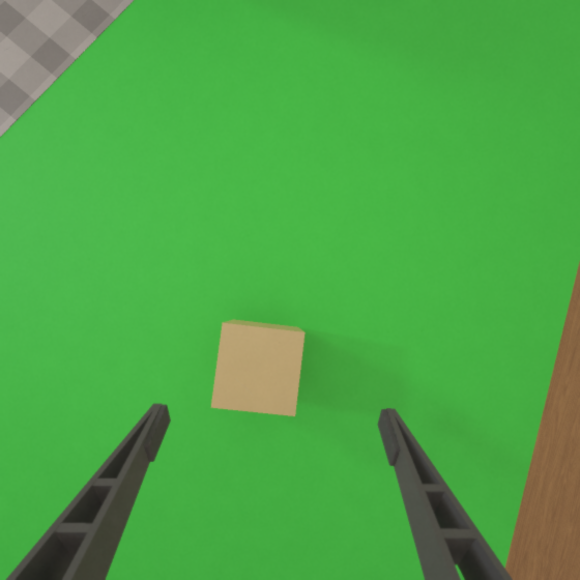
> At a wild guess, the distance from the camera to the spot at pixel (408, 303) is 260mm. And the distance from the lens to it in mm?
209mm
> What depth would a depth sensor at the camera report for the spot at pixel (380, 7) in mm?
222mm
